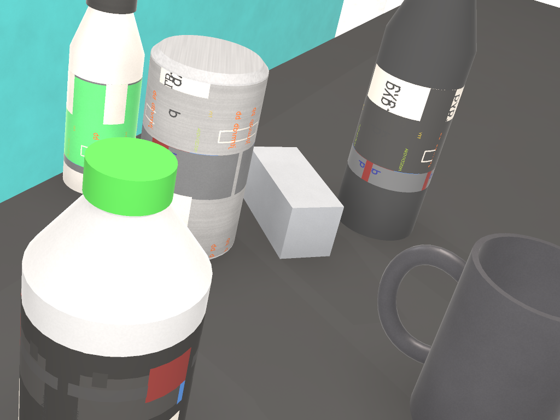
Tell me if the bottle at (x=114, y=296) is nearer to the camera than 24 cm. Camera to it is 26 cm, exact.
No.
